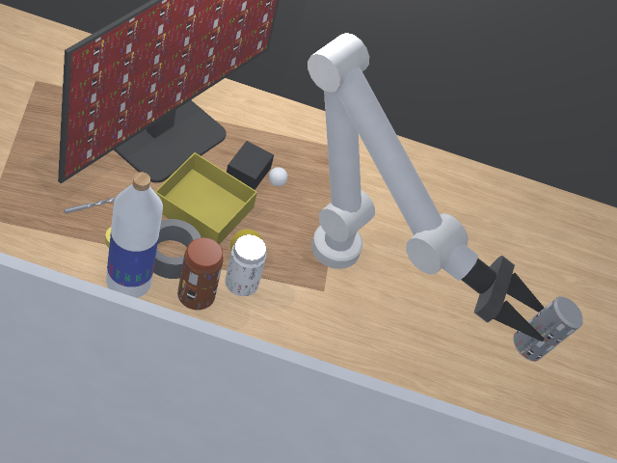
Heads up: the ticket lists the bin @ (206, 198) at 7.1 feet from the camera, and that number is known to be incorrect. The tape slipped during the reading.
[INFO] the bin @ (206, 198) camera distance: 9 feet
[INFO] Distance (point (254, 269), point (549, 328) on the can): 1.9 feet
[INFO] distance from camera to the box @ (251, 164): 9.1 feet
